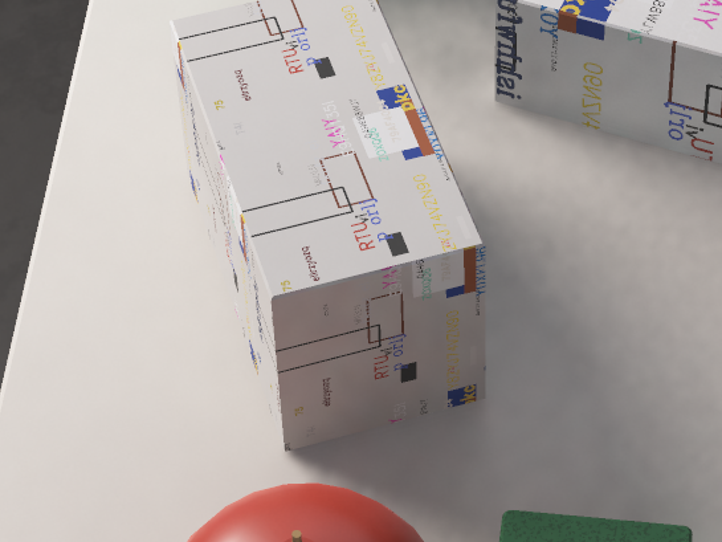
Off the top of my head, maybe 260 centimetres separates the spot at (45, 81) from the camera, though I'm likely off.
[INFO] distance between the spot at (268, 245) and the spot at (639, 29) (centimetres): 16.4
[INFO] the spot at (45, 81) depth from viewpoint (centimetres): 188.1
